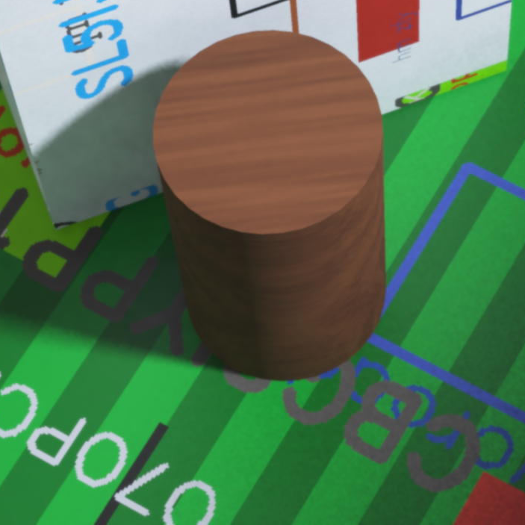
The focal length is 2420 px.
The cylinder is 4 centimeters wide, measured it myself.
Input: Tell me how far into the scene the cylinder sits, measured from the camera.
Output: ~42.4 centimeters
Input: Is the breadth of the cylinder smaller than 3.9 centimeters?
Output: Nope
